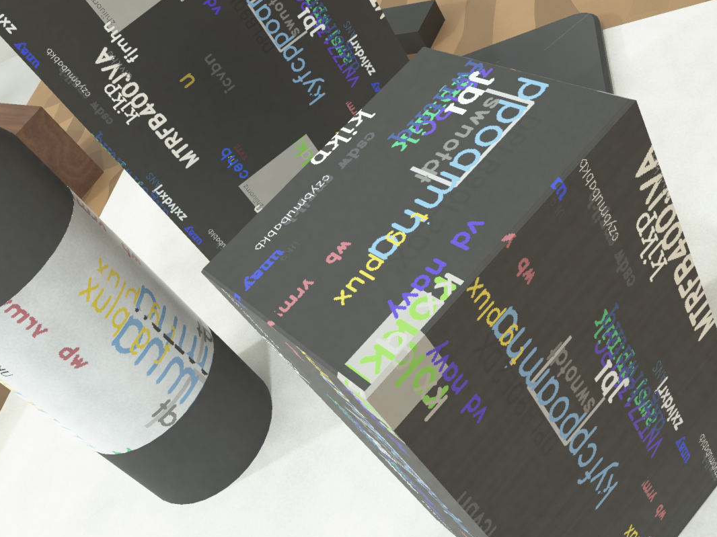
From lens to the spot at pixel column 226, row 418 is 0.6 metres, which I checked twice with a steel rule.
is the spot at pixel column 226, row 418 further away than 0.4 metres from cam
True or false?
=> true
